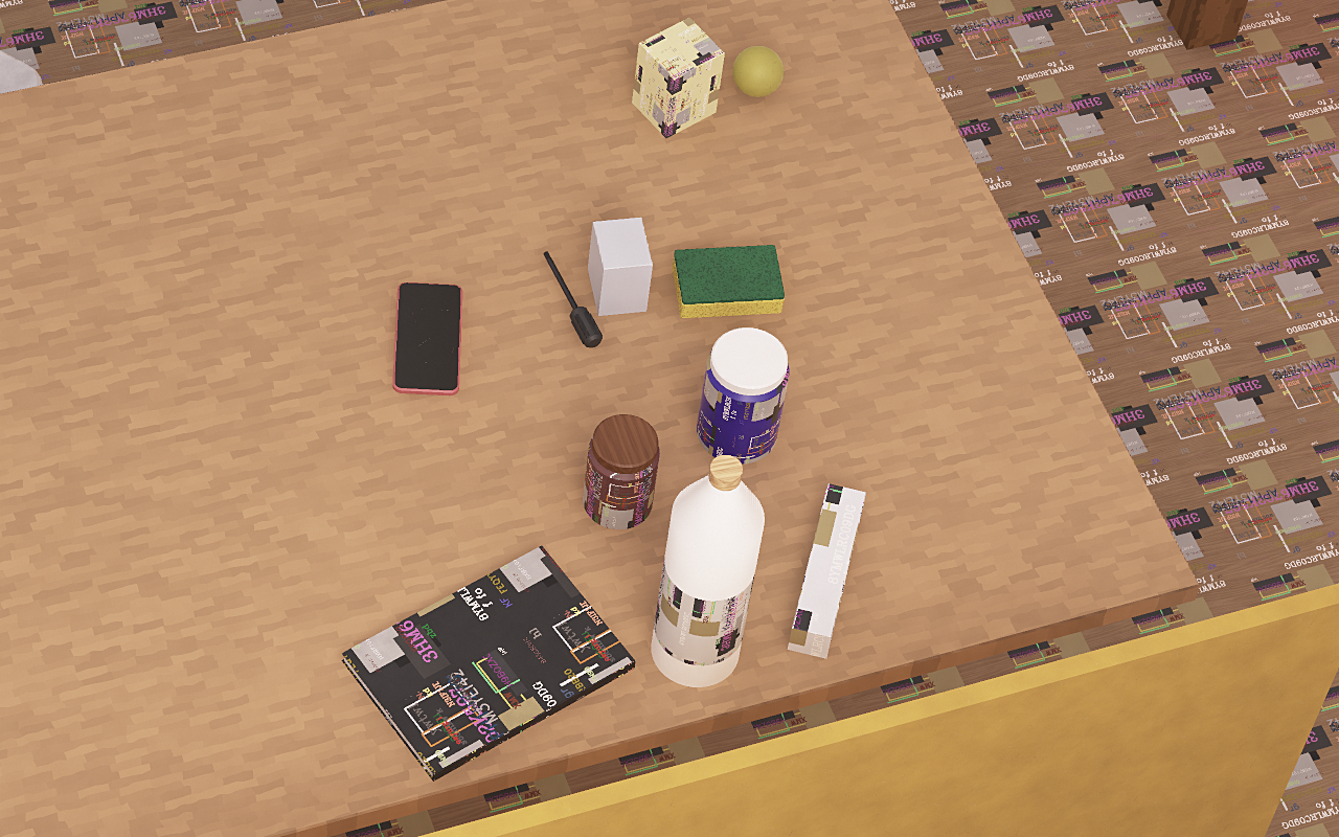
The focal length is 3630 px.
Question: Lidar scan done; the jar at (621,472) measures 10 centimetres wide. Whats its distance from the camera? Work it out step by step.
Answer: Real span ≈ 10.0 cm (your figure)
Opposite edges: (587, 467), (656, 477)
Apparent span = √((656 - 587)² + (477 - 467)²) = 70 px
Depth = focal length · real span / apparent span = 3630 · 10.0 / 70 = 518.6 cm
